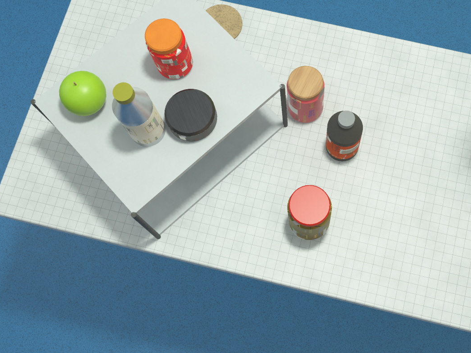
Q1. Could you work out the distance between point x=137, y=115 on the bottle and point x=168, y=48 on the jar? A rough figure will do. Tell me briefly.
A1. Somewhere around 13 centimetres.

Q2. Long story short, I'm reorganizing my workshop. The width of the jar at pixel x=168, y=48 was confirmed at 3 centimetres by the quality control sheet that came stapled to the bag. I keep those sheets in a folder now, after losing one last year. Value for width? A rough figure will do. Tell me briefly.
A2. 3 centimetres

